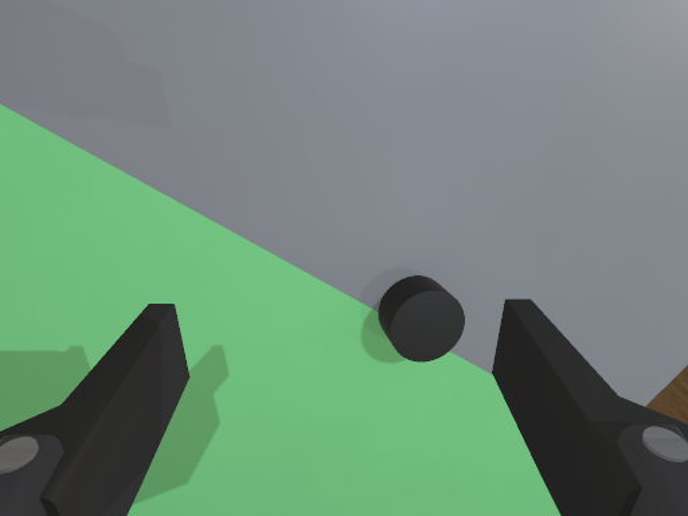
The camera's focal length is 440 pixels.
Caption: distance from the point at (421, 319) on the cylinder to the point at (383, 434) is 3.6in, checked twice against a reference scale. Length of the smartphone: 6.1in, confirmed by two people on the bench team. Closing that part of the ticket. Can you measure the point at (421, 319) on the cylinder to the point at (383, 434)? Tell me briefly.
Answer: 3.6in
